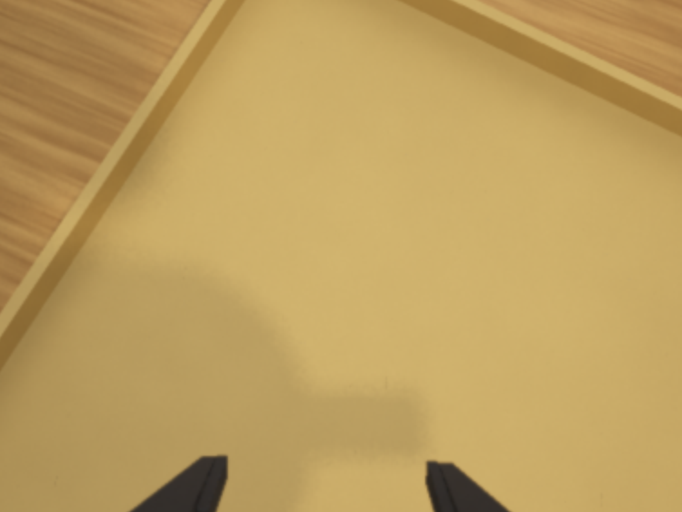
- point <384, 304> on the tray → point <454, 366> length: 24 millimetres
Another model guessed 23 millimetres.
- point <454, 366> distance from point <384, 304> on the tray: 24 millimetres
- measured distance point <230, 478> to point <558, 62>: 142 millimetres
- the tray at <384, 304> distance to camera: 185 millimetres
